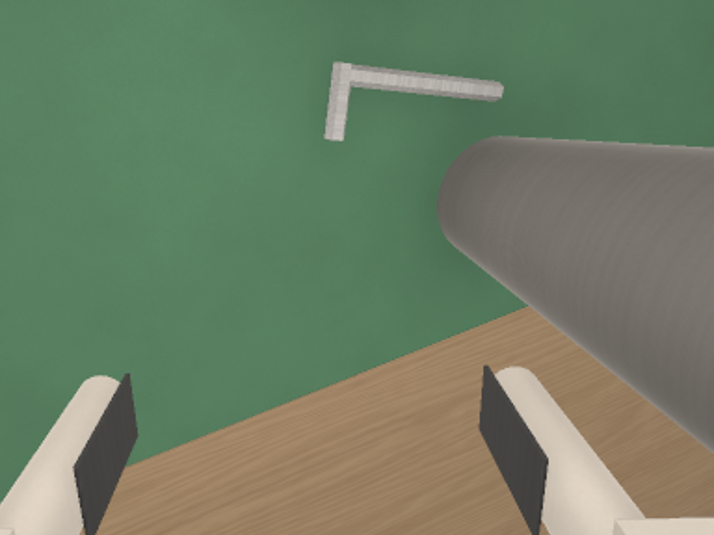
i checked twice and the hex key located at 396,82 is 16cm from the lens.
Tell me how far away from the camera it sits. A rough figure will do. 16cm
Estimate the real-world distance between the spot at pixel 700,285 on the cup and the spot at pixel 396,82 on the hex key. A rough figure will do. 10cm
